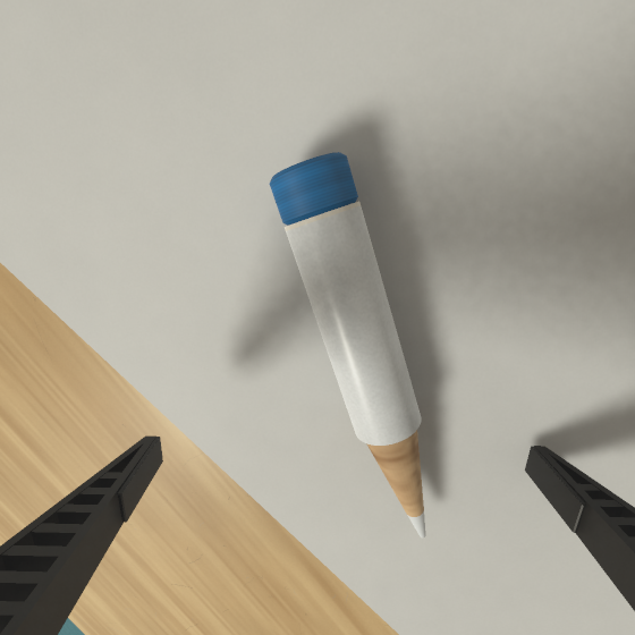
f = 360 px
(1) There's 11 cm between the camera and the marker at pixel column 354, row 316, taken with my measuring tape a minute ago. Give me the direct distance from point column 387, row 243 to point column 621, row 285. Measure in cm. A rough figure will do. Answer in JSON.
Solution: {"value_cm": 7}
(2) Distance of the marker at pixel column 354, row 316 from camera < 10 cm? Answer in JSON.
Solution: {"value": false}
